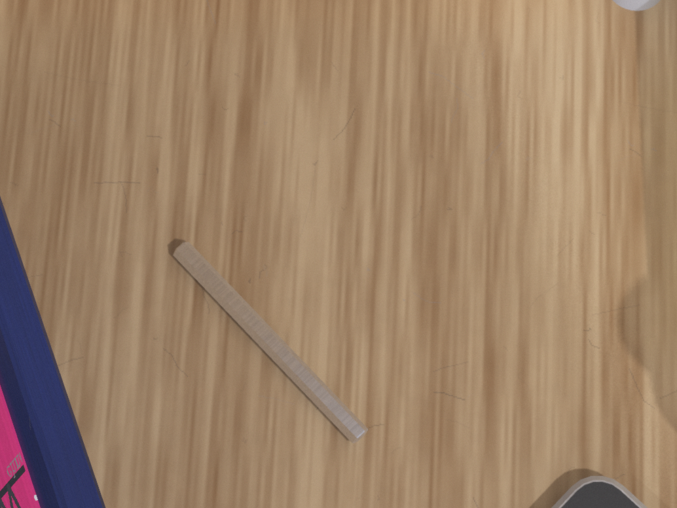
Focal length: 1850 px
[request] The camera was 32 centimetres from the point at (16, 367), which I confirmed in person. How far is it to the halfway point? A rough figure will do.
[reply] That comes to 16 centimetres.
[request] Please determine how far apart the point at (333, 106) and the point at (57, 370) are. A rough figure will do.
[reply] I get 24 centimetres.
